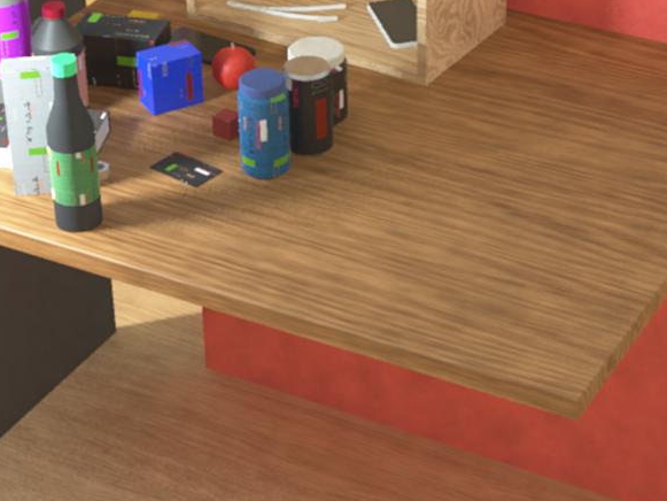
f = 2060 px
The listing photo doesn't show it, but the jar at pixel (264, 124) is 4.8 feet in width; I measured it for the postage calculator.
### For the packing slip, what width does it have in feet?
4.8 feet can't be right. It looks like about 0.2 feet.

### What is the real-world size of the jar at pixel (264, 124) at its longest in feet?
0.5 feet

